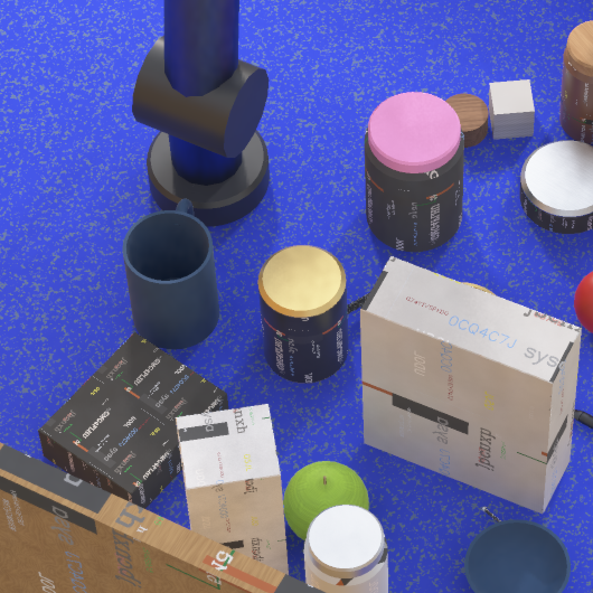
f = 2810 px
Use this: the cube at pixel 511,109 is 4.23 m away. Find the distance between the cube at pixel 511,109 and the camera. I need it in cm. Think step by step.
Depth ≈ 423.0 cm (as stated)
No estimate is needed, so the answer is 423.0 cm.
